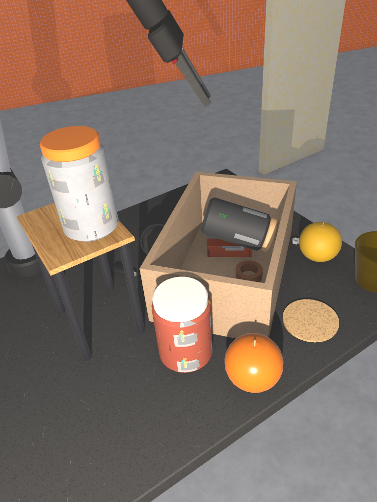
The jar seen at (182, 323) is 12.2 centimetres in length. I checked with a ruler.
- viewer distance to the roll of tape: 68.9 centimetres.
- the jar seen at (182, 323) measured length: 12.2 centimetres.
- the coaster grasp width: 7.7 centimetres.
